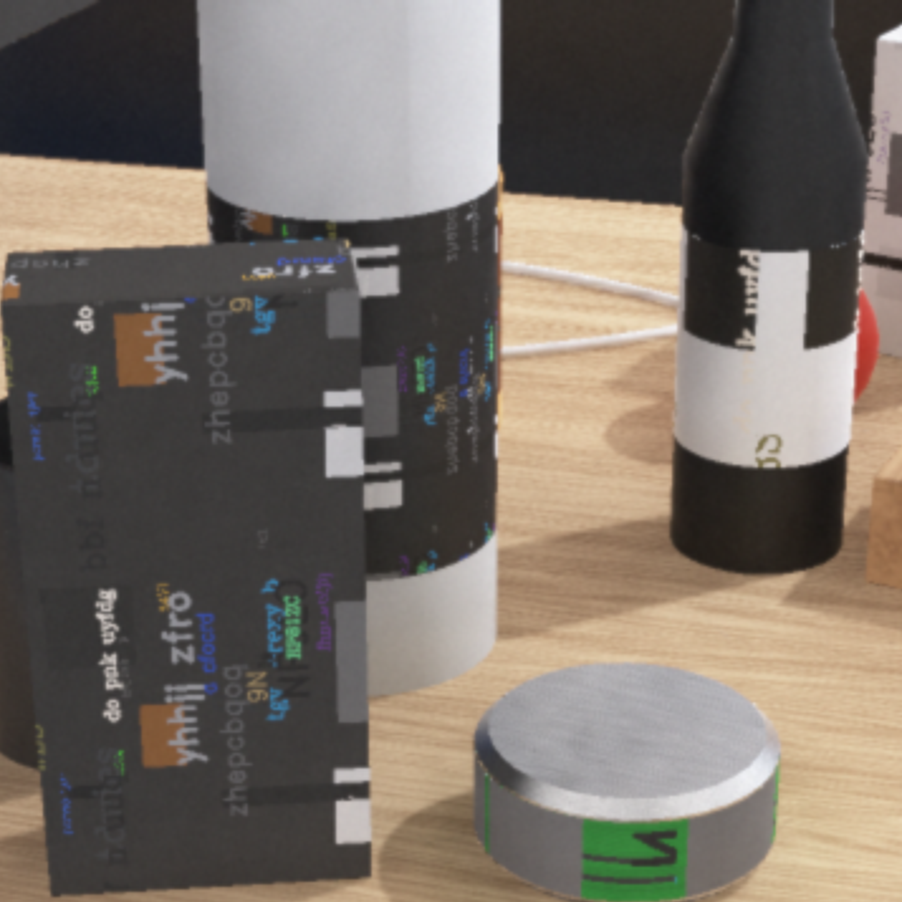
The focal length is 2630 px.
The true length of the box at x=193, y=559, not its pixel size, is 176 millimeters.
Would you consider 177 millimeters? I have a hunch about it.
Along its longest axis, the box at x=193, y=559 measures 176 millimeters.
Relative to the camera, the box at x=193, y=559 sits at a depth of 678 millimeters.
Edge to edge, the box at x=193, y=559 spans 88 millimeters.
